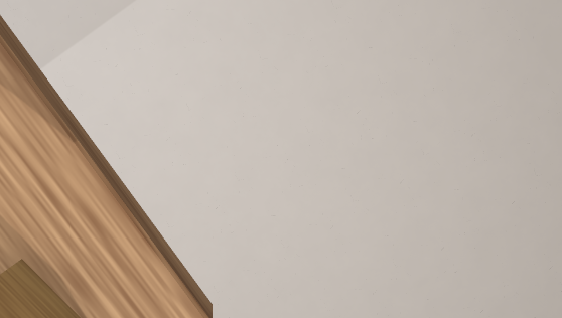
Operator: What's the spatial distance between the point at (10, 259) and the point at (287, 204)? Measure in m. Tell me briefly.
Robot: Straight line: 0.799 m.
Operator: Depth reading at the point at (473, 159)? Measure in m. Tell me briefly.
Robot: 1.067 m, roughly.
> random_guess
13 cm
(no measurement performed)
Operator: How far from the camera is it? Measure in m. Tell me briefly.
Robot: Somewhere near 1.067 m.
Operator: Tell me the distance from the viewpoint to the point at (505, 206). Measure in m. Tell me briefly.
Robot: About 1.087 m.
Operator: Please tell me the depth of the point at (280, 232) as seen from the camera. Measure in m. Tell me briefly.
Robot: About 1.02 m from the camera.
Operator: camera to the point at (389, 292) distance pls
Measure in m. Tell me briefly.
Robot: Roughly 1.068 m.
